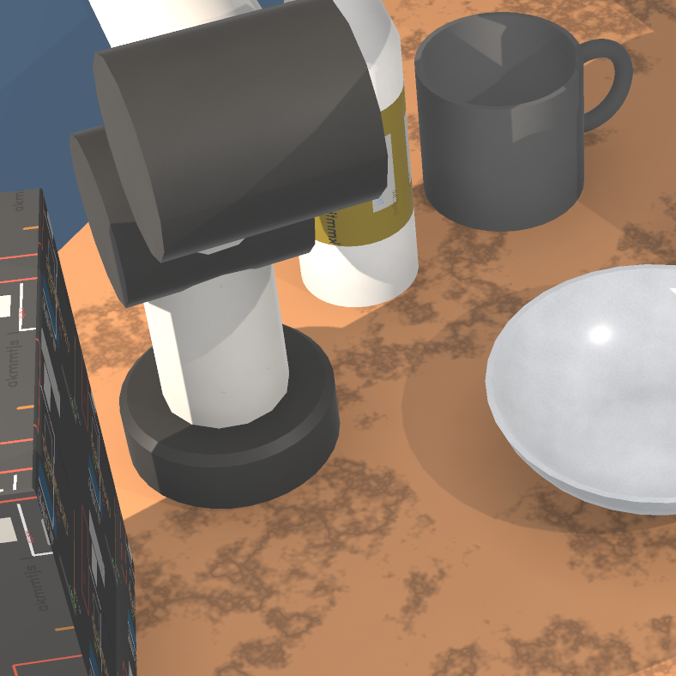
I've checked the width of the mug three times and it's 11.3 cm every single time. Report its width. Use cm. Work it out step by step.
Physical size ~ 11.3 cm (given)
There's nothing to calculate: the width is 11.3 cm.
